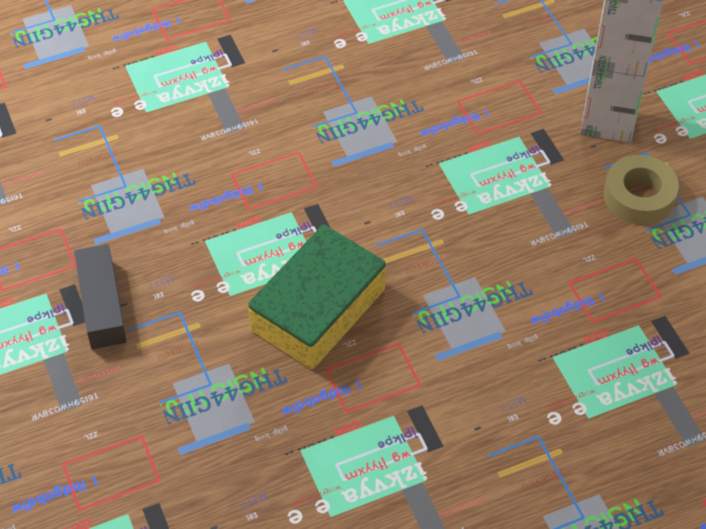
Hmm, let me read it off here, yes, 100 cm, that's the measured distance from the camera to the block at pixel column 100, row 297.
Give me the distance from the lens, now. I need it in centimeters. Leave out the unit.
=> 100
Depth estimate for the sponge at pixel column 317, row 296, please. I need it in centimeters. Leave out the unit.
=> 99
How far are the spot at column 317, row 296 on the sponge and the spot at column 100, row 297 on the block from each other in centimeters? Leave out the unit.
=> 14
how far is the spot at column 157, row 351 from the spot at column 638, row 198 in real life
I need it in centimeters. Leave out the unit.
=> 34
